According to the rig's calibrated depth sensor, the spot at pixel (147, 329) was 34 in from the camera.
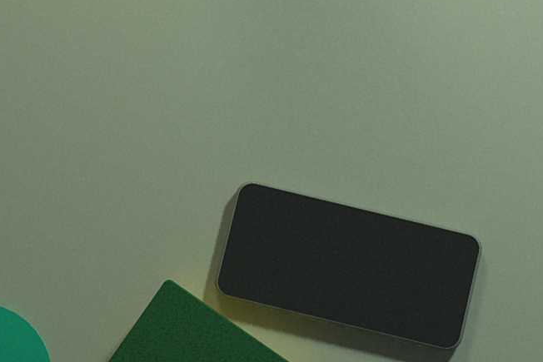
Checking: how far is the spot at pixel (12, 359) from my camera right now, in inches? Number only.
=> 34.8
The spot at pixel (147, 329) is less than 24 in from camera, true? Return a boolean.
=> false
